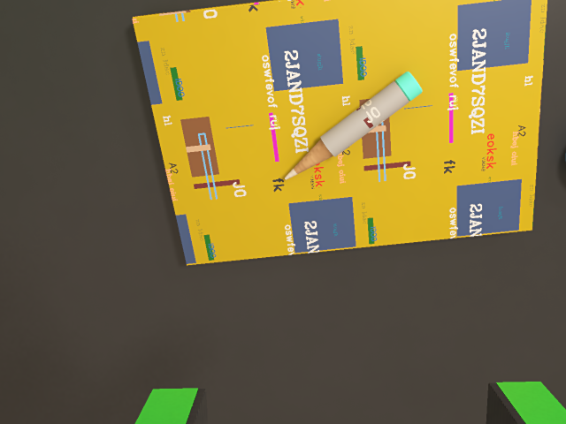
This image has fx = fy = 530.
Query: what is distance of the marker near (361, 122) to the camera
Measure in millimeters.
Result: 325 millimeters
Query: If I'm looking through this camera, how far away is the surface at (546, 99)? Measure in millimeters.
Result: 353 millimeters
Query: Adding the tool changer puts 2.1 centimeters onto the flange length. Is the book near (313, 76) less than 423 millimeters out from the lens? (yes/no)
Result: yes
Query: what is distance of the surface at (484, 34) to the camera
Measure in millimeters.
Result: 318 millimeters
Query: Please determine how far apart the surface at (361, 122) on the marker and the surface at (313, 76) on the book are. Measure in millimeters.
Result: 42 millimeters
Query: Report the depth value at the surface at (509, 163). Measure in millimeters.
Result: 349 millimeters
